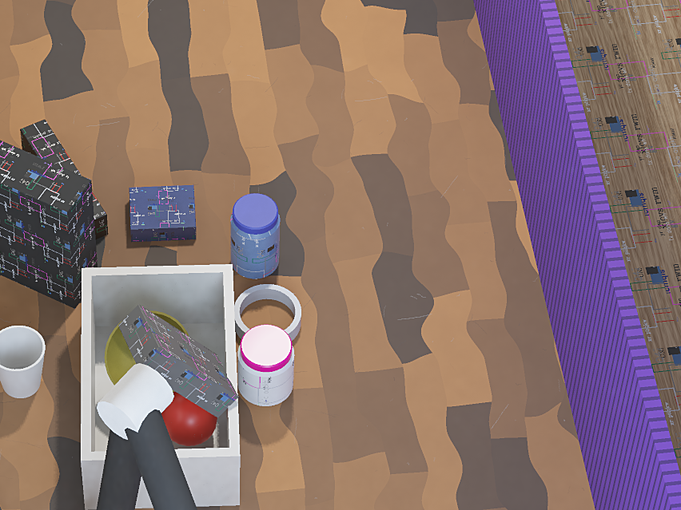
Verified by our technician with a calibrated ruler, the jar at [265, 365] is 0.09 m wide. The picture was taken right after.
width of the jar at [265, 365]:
0.09 m
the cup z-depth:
4.26 m
